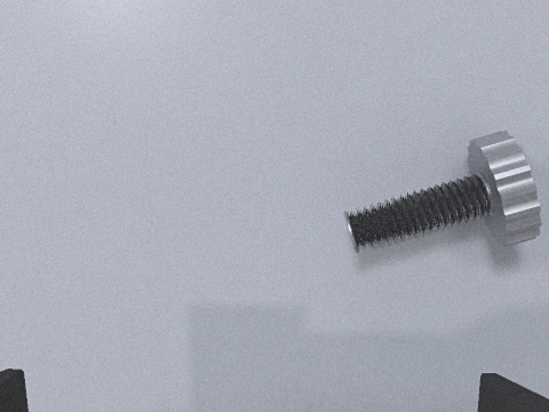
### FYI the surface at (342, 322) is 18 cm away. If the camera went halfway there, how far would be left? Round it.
9 cm

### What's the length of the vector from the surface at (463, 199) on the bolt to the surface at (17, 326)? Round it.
14 cm

